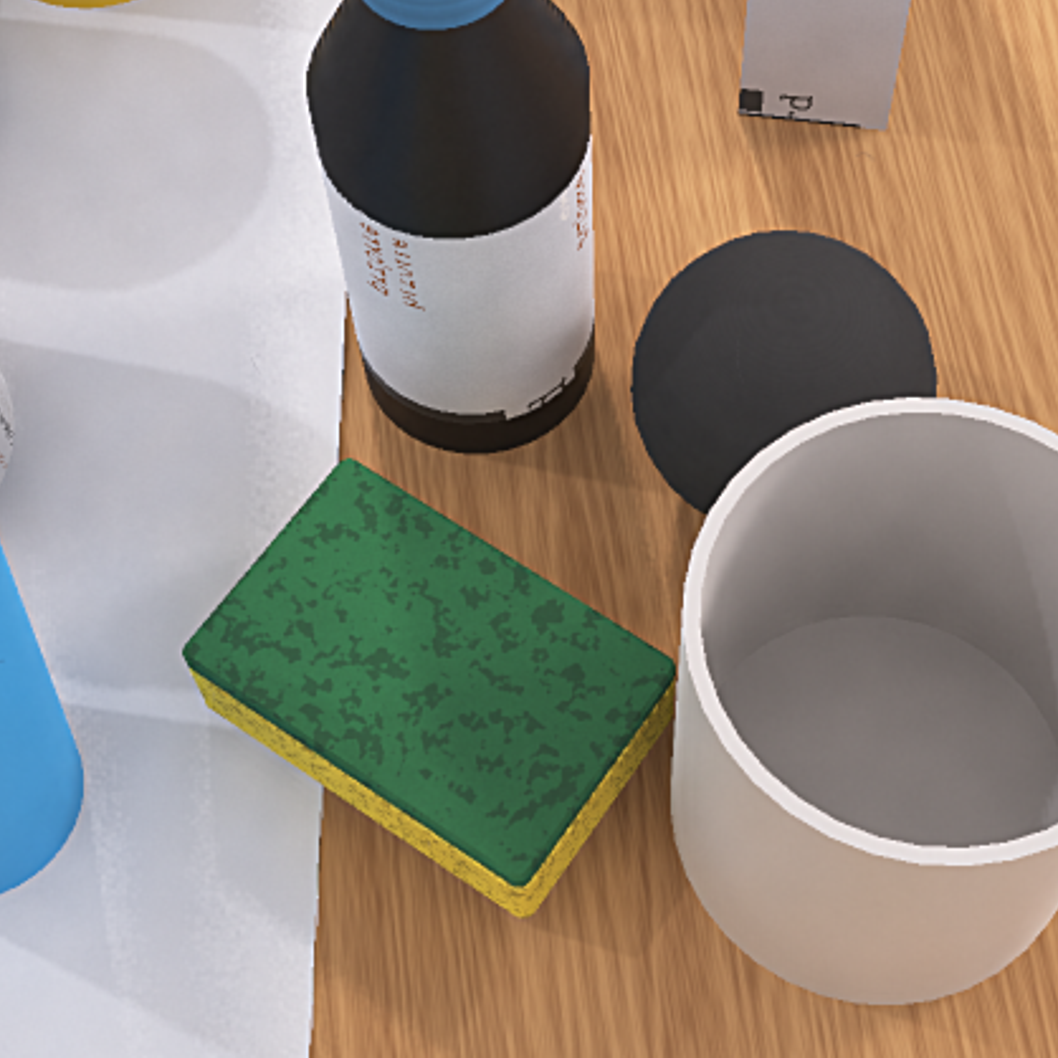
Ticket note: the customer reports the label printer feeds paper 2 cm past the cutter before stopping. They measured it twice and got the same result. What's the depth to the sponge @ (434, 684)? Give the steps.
Physical size: about 8.8 cm
Opposite edges: (258, 559), (610, 798)
Size in pixels = sqrt((610 - 258)^2 + (798 - 559)^2) = 425 px
Focal length: about 2080 px
Depth = focal length * physical size / size in pixels = 2080 * 8.8 / 425 = 43.1 cm
